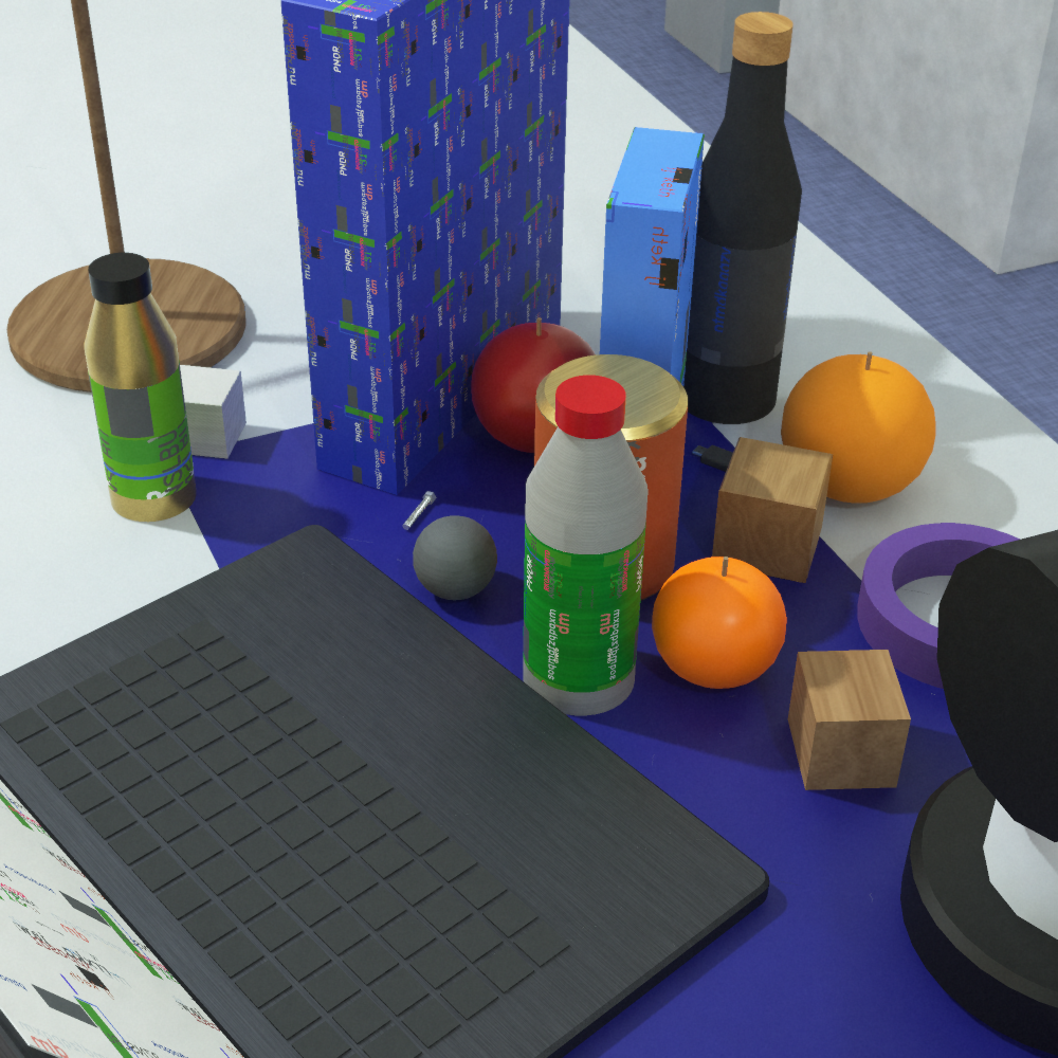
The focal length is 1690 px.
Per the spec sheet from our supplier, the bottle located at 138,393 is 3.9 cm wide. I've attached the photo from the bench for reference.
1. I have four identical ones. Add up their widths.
15.6 cm
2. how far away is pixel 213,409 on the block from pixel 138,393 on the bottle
6.9 cm
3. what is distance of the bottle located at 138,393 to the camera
74.2 cm
